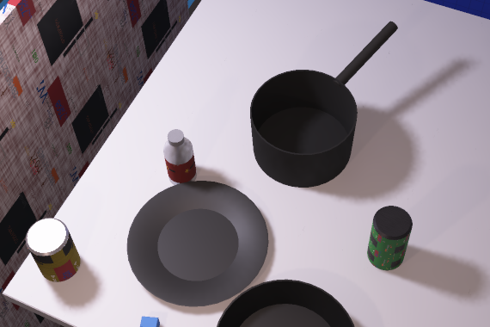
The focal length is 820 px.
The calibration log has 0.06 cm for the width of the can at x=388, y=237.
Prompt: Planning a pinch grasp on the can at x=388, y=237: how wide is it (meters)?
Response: About 0.06 meters, going by the photo. Is 0.06 cm a typo?

